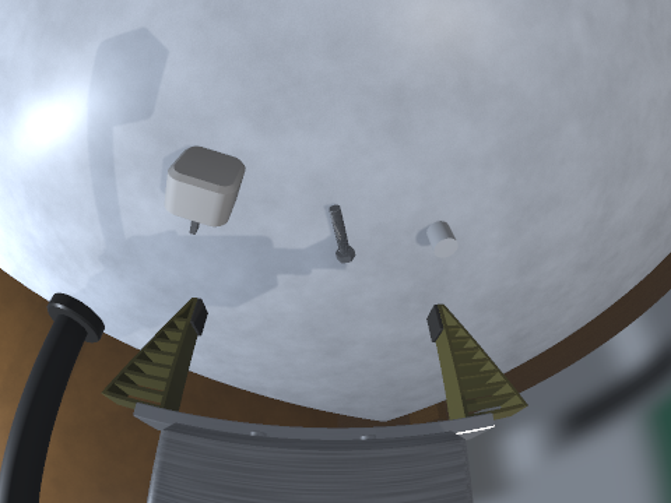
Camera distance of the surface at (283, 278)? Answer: 244 mm.
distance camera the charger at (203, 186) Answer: 136 mm.
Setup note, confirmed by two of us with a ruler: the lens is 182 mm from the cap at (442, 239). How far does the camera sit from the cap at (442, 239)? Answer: 182 mm.
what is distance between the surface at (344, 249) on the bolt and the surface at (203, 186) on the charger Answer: 102 mm.
